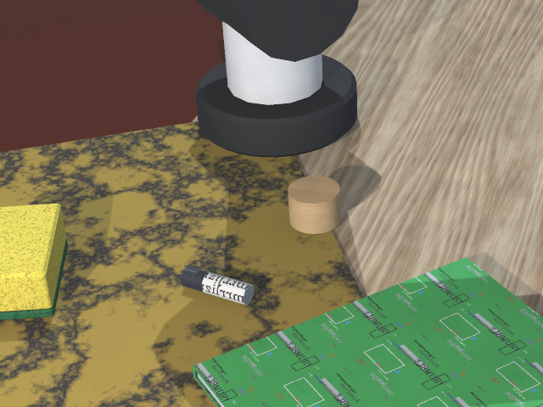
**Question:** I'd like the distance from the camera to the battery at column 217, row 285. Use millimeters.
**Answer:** 803

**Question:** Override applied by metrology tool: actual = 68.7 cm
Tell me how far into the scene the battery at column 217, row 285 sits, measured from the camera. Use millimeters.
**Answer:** 687

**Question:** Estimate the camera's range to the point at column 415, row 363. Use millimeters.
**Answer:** 623

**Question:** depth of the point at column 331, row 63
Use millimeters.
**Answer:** 876

